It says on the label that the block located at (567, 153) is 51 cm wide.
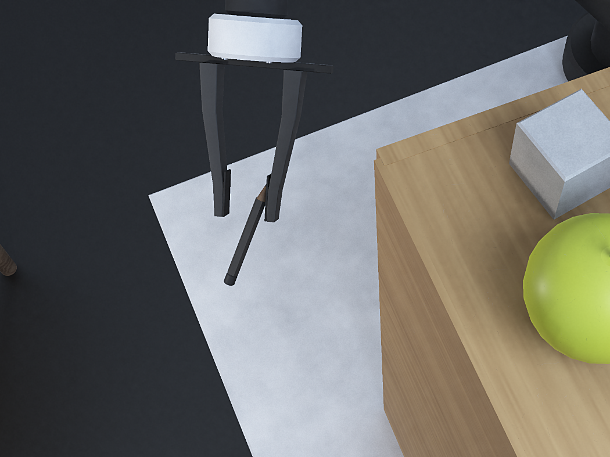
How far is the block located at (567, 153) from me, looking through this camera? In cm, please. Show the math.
51 cm can't be right, so I'll go by the picture.
Actual size ≈ 5.1 cm
Opposite edges: (526, 185), (608, 120)
Apparent size = √((608 − 526)² + (185 − 120)²) = 105 px
Focal length ≈ 970 px
Depth = focal length × actual size ÷ apparent size = 970 × 5.1 ÷ 105 = 47.1 cm
